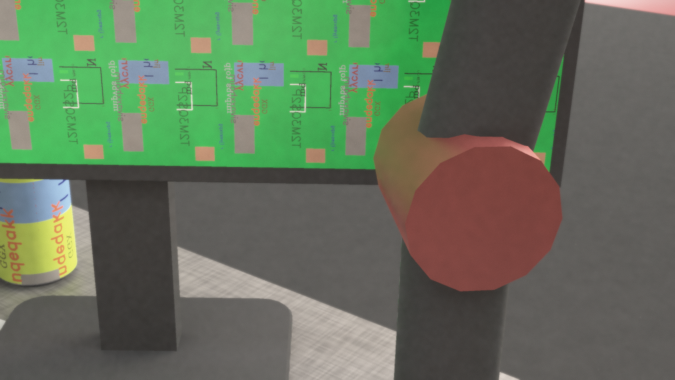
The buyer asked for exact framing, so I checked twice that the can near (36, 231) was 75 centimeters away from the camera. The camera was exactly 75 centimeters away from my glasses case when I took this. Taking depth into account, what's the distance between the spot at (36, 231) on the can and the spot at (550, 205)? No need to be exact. The segment joining the spot at (36, 231) on the can and the spot at (550, 205) has a length of 46 centimeters.
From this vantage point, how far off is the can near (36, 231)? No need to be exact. The can near (36, 231) is at a depth of 75 centimeters.
